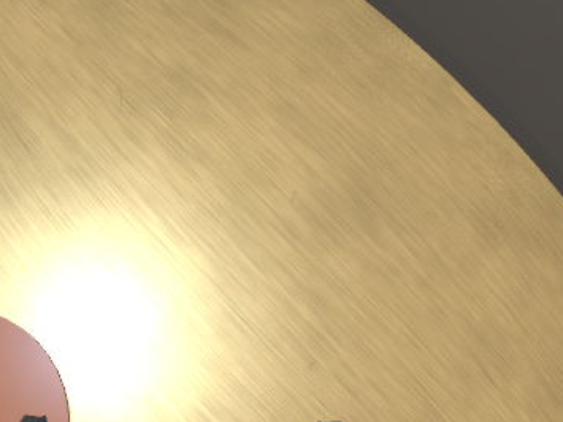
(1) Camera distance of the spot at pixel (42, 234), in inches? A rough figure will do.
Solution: 8 in
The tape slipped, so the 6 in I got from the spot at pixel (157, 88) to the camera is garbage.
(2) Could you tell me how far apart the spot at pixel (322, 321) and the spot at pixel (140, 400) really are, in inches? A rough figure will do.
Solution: 4 in
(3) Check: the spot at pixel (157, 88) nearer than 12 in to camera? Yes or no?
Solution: Yes
